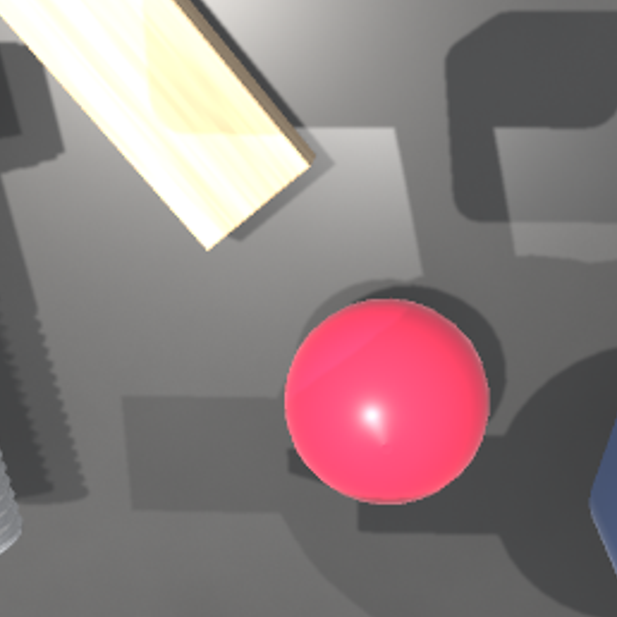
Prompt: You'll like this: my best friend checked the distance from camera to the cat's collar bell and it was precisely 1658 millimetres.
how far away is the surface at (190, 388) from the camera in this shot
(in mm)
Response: 184 millimetres.

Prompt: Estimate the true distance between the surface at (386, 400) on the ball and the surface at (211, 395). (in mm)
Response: 57 millimetres.

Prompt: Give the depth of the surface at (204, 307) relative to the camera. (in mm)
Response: 177 millimetres.

